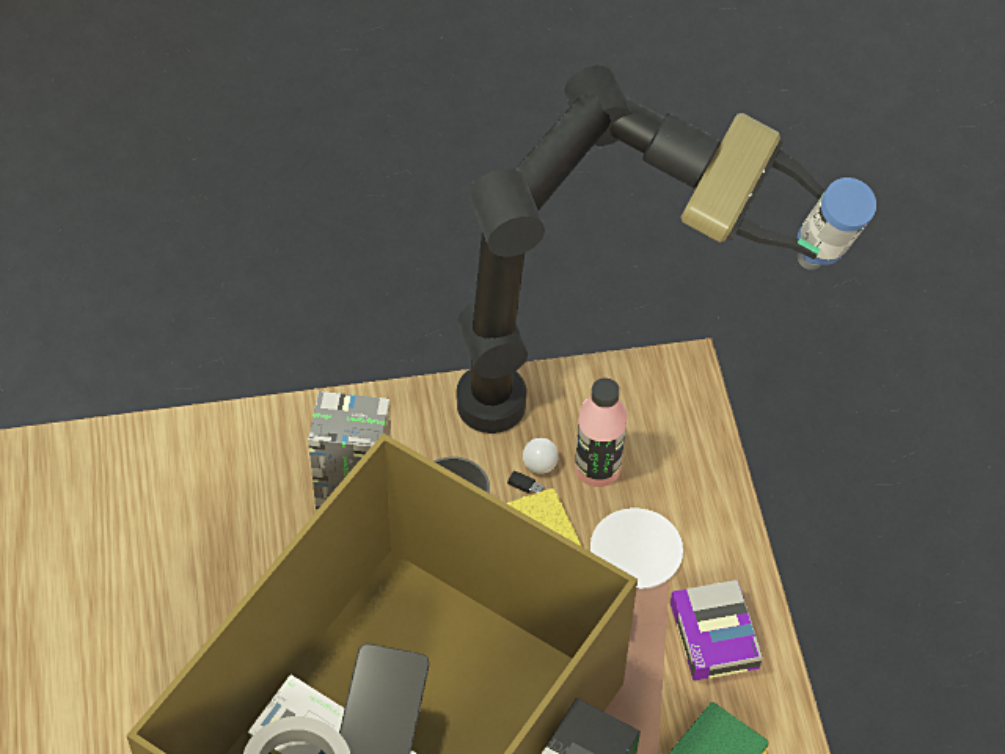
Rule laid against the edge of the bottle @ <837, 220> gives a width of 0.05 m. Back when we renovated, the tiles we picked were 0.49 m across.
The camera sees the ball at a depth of 2.06 m.
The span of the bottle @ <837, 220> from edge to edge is 0.05 m.
